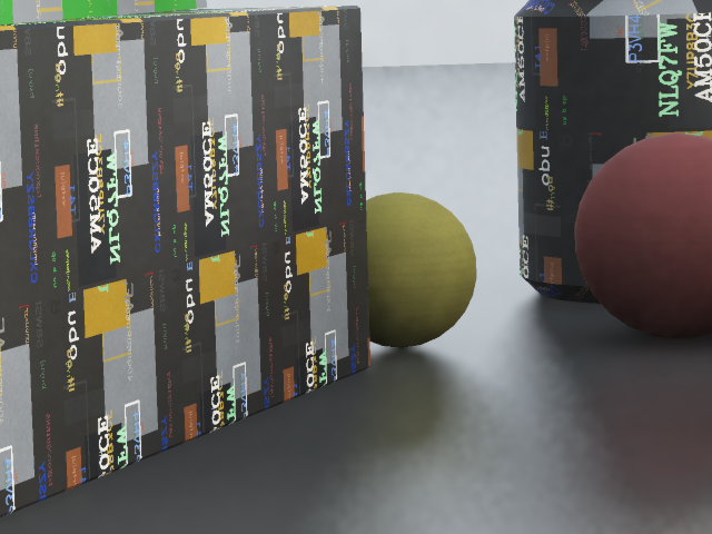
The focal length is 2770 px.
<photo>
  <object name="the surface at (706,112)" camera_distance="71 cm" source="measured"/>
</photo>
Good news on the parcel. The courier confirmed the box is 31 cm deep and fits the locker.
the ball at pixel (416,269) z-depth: 63.2 cm
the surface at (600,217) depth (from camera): 63.8 cm
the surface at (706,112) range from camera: 71 cm
